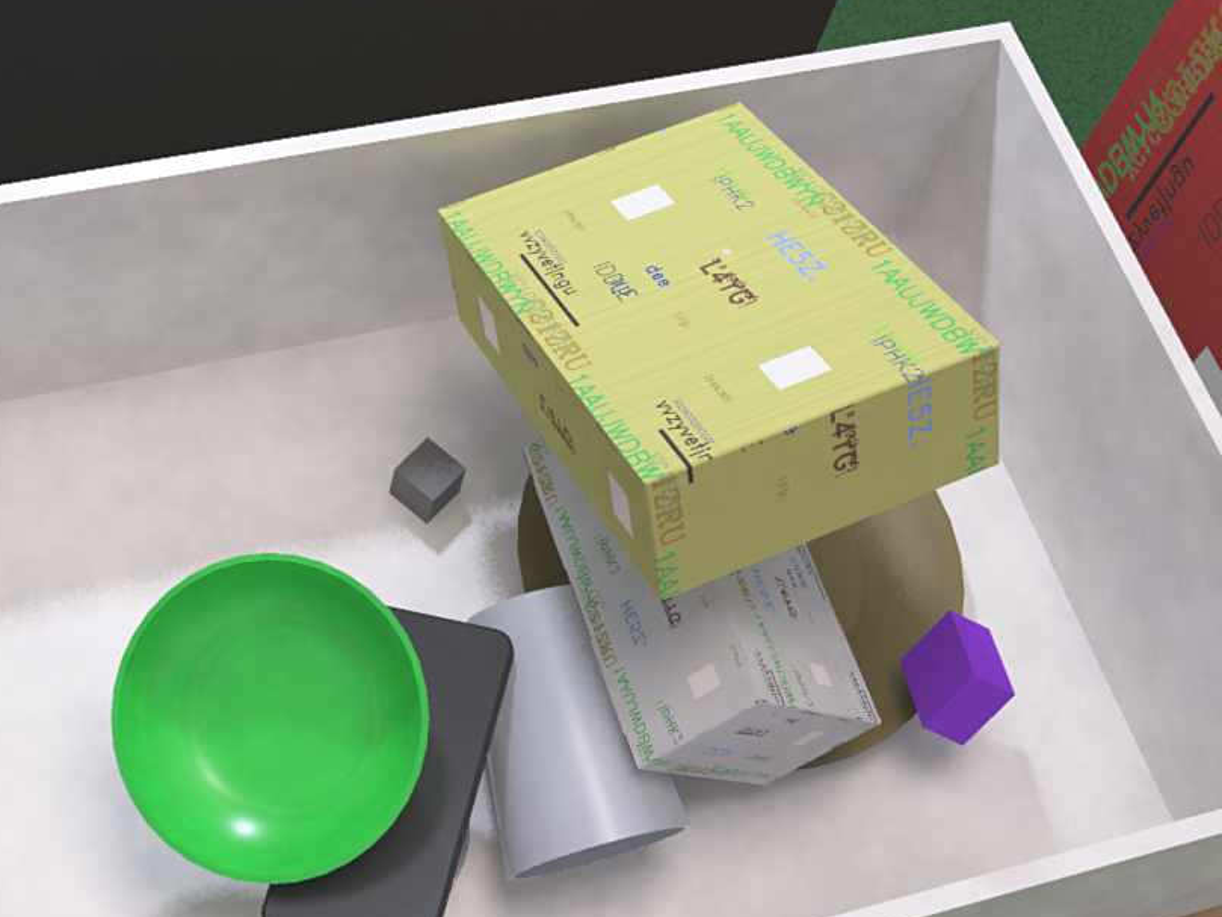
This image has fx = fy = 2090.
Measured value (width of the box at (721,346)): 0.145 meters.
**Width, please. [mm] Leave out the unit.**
145

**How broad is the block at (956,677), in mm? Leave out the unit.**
42

